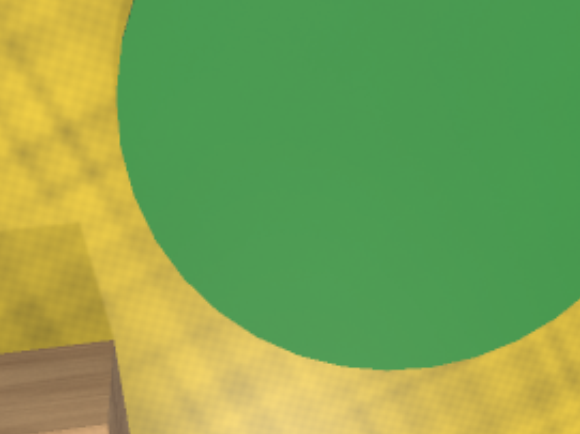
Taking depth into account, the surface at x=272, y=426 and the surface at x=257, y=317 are 2.4 cm apart.
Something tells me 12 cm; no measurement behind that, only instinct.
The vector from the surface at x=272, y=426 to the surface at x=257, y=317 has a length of 2.4 cm.
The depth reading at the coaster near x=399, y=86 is 19.6 cm.
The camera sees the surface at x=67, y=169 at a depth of 20.1 cm.
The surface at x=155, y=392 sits 21.5 cm from the camera.
